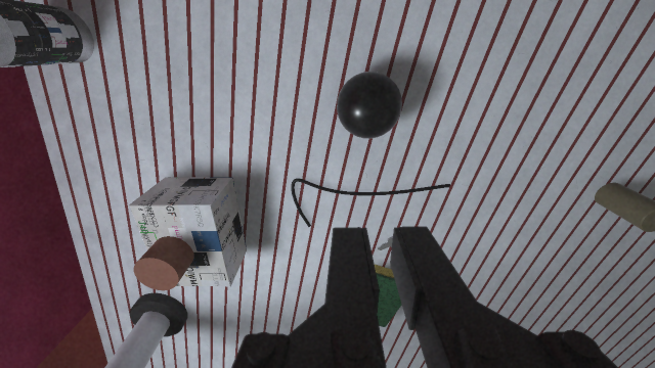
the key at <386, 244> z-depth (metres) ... 0.403
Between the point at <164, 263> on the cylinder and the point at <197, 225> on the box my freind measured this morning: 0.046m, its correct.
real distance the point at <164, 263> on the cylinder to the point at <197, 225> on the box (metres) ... 0.046
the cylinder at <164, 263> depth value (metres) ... 0.272
